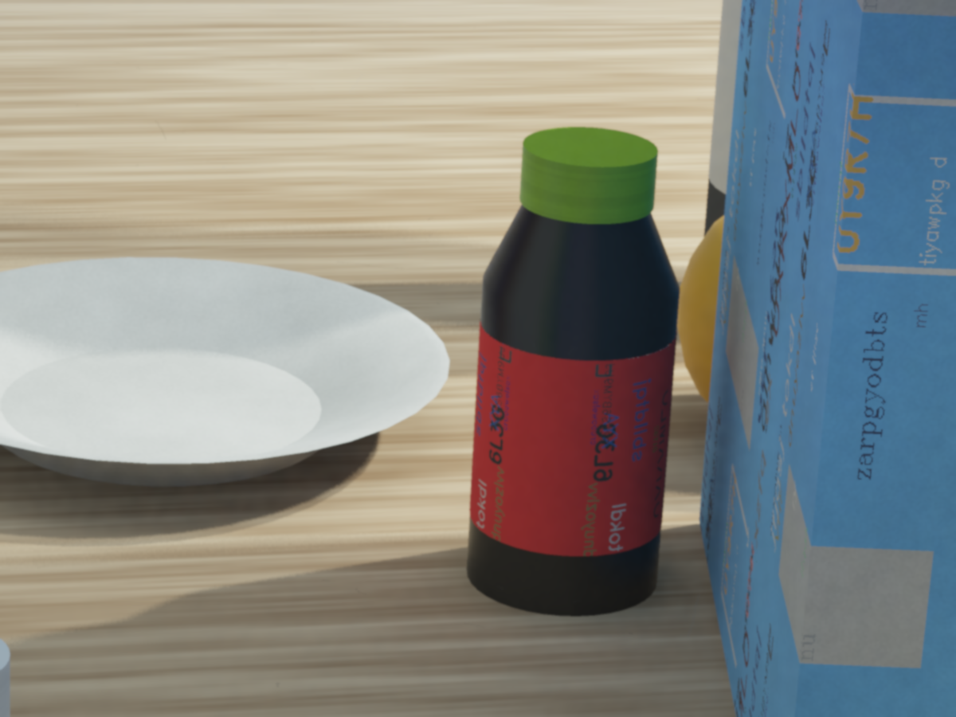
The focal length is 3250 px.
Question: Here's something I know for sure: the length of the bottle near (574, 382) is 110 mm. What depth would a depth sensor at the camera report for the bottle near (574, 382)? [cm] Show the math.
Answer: True size ≈ 11.0 cm (your figure)
Opposite edges: (558, 615), (592, 127)
Size in pixels = √((592 - 558)² + (615 - 127)²) = 489 px
Depth = focal length · true size / size in pixels = 3250 · 11.0 / 489 = 73.1 cm
